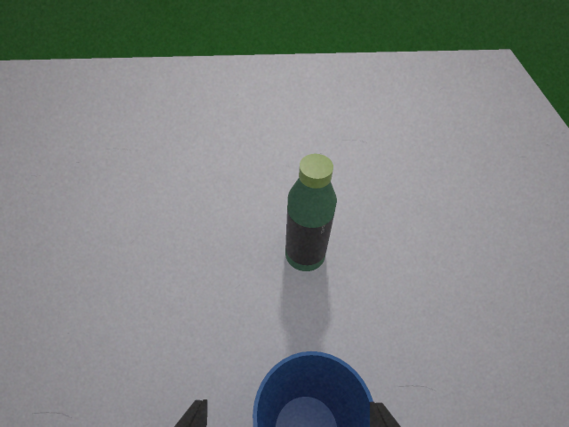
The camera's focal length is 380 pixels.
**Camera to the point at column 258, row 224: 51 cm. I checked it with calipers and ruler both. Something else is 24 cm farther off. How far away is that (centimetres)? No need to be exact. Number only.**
75

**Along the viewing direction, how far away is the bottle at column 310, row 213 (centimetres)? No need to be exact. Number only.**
38

